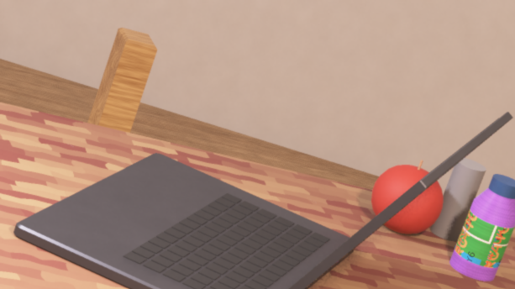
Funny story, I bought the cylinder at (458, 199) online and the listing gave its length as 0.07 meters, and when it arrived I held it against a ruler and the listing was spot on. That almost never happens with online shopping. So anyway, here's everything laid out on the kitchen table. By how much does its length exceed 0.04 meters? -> 0.03 meters.
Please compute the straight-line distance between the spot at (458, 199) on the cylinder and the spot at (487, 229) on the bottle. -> ~0.08 meters.
